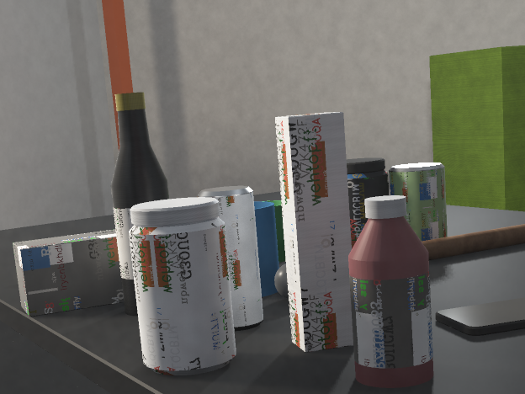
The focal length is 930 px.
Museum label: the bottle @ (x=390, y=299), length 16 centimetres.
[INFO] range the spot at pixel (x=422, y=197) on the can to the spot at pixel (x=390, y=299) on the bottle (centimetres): 67
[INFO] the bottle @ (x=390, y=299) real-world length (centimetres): 16
